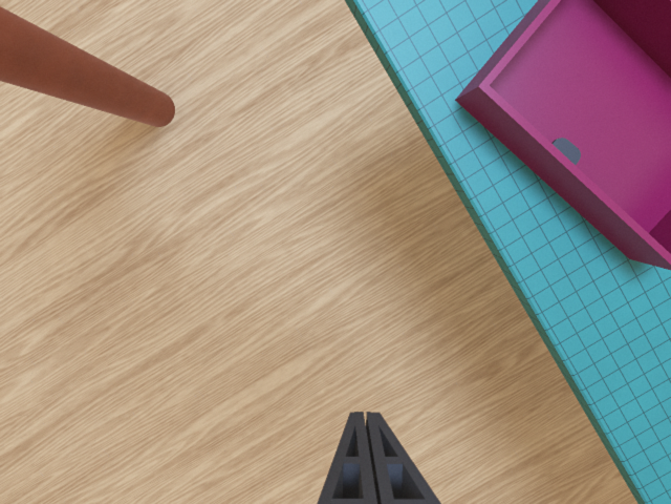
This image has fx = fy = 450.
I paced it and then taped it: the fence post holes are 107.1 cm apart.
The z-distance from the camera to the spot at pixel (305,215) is 123 cm.
